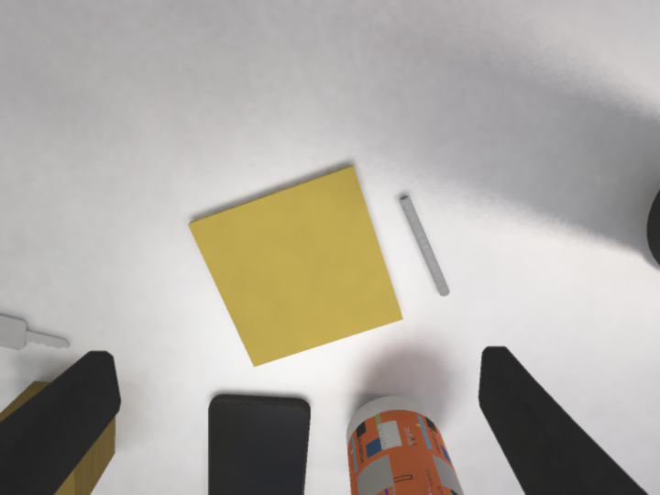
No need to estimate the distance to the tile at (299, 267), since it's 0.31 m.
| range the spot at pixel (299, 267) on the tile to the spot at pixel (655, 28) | 0.282 m |
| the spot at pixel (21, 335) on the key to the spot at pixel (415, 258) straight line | 0.304 m |
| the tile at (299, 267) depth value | 0.31 m |
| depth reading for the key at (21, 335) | 0.325 m |
